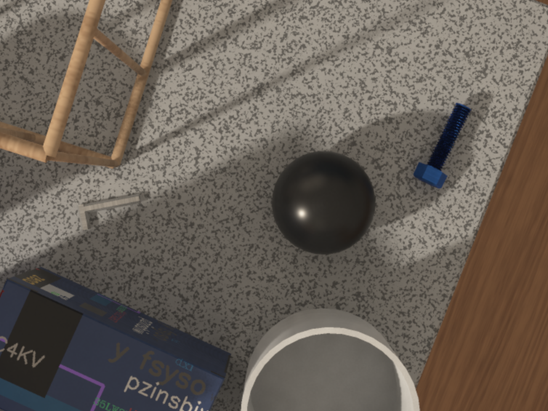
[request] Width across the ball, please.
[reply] 2.2 in
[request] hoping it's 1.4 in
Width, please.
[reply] 2.2 in
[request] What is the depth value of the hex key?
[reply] 23.9 in
